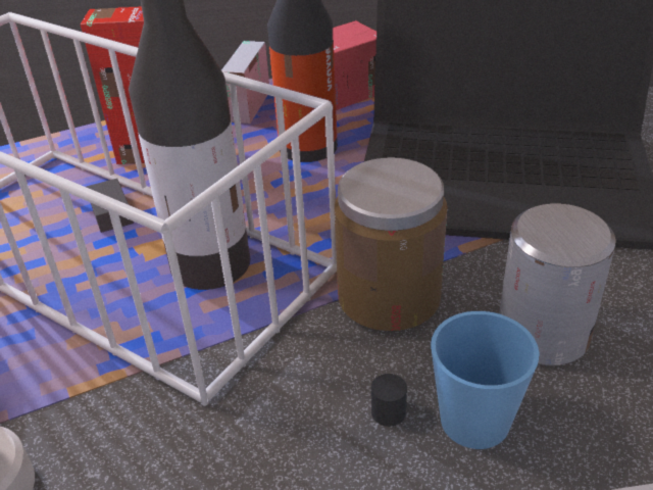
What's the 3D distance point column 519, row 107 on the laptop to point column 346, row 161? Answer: 0.208 m
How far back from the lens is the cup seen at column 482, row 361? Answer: 0.542 m
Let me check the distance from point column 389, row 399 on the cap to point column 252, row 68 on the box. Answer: 0.505 m
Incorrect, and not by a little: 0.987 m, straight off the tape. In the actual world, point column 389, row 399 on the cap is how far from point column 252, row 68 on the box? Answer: 0.987 m
